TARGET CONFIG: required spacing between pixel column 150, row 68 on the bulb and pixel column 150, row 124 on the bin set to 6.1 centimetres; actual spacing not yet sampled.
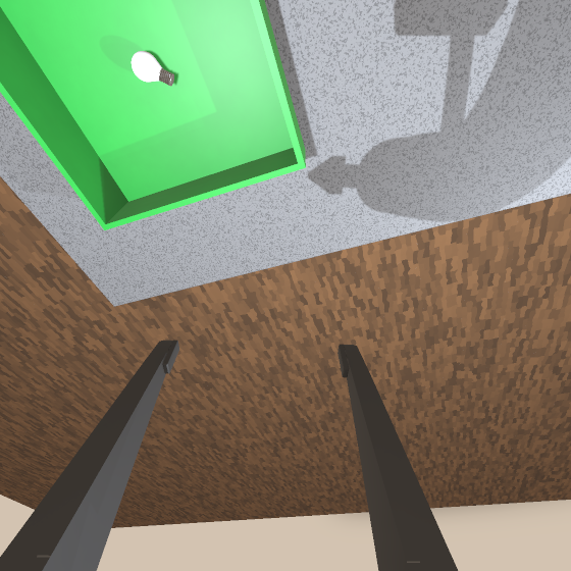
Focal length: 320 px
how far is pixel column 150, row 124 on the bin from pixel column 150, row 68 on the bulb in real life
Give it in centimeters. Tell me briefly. About 7.4 centimetres.
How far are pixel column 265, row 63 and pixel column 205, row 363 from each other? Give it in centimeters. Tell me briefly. Looks like 196.3 centimetres.
